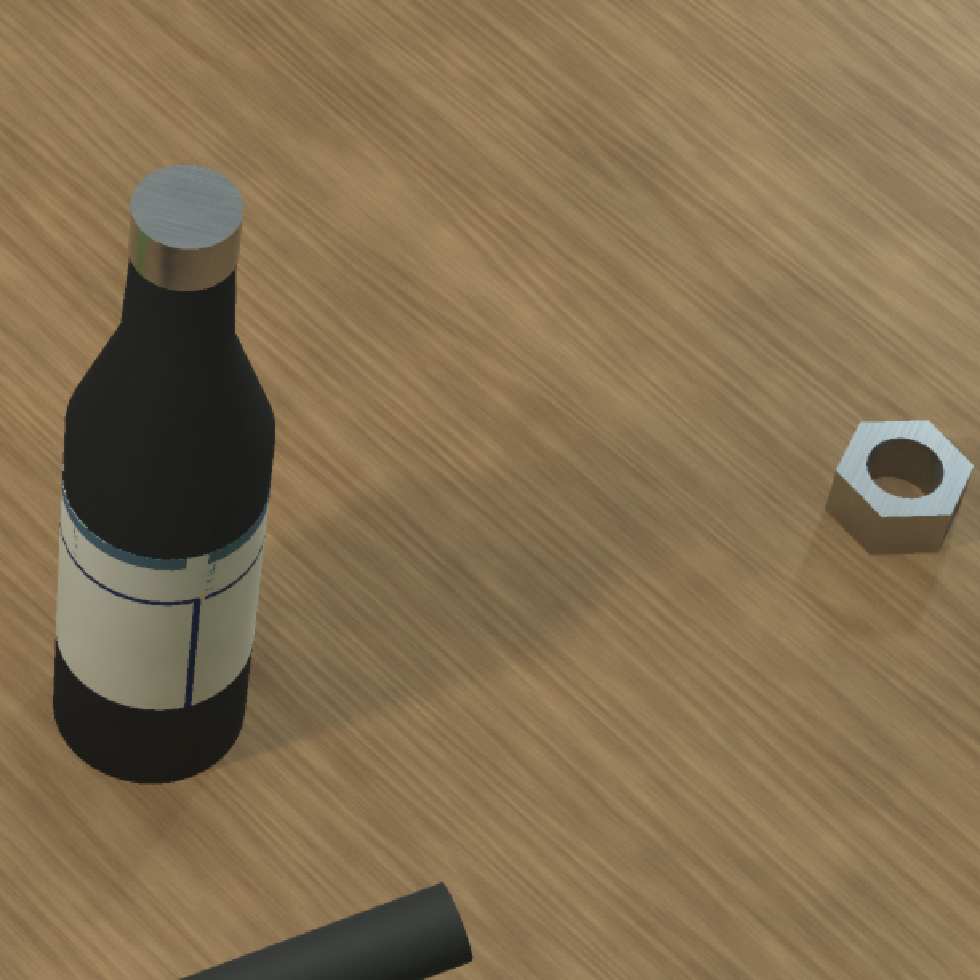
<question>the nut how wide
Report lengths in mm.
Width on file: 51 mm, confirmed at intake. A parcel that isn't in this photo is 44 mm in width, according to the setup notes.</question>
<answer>51 millimetres</answer>
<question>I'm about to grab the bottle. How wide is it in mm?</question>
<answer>76 millimetres</answer>
